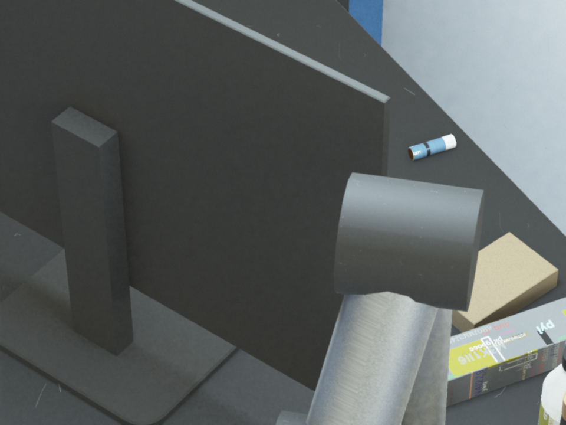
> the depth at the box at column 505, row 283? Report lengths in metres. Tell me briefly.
Approximately 2.07 m.
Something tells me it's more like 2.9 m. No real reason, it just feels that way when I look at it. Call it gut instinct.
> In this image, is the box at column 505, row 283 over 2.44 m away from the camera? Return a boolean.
False
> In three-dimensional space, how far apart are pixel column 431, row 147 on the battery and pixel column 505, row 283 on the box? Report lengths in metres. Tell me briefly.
0.22 m
